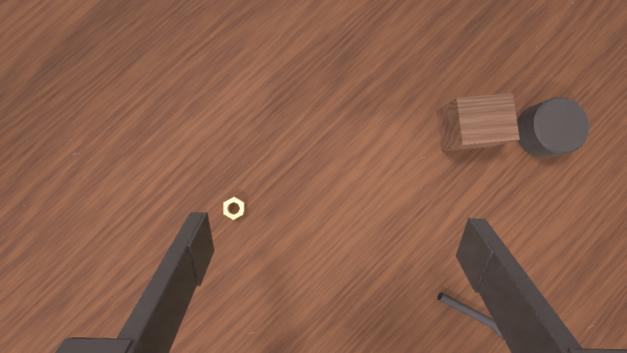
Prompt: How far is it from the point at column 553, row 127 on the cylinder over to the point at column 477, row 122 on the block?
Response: 2.3 in

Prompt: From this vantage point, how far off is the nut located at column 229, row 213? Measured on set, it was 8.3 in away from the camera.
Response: 8.3 in

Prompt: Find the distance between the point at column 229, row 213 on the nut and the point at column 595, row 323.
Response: 10.7 in

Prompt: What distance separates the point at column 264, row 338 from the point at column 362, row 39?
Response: 8.7 in

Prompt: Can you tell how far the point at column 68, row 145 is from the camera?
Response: 8.4 in

